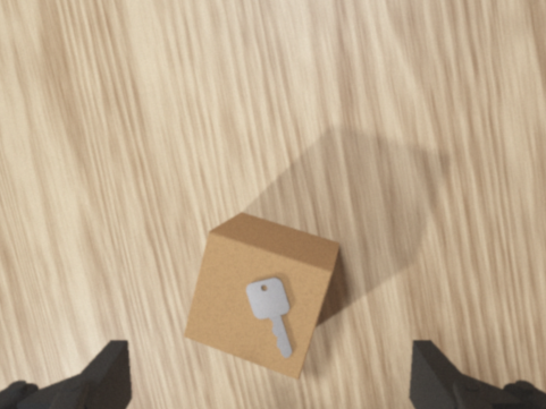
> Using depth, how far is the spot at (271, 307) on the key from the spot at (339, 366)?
Taking depth into account, the spot at (271, 307) on the key and the spot at (339, 366) are 111 mm apart.
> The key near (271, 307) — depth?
The distance from the camera to the key near (271, 307) is 249 mm.
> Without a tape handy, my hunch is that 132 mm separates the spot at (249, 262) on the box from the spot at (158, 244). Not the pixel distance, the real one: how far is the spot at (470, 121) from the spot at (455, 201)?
A straight line from the spot at (470, 121) to the spot at (455, 201) would be 53 mm long.
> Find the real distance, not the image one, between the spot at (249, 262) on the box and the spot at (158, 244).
The direct distance between the spot at (249, 262) on the box and the spot at (158, 244) works out to 120 mm.
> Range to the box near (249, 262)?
The camera sees the box near (249, 262) at a depth of 251 mm.
